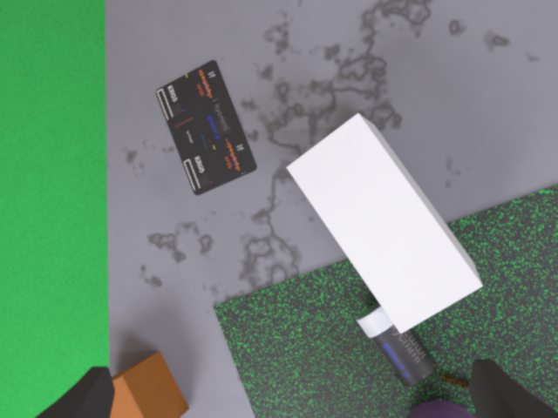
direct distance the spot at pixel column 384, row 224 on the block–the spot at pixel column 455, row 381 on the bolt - 13 cm
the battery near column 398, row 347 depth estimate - 30 cm
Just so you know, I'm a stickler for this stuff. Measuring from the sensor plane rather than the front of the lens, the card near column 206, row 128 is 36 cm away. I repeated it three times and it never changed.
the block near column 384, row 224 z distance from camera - 26 cm
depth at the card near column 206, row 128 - 36 cm
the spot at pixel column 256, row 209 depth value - 35 cm
